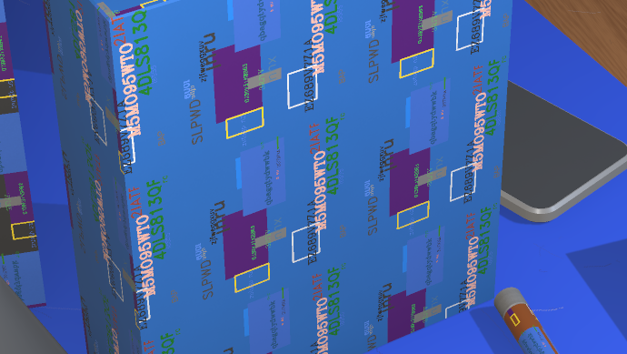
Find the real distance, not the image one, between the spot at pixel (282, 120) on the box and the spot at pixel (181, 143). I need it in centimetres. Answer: 4 centimetres.
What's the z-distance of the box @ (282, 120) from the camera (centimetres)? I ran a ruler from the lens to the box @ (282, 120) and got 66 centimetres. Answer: 66 centimetres.
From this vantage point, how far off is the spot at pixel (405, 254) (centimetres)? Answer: 74 centimetres.
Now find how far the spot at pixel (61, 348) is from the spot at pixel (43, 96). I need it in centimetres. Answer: 46 centimetres.
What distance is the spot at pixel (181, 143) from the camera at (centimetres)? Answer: 64 centimetres.
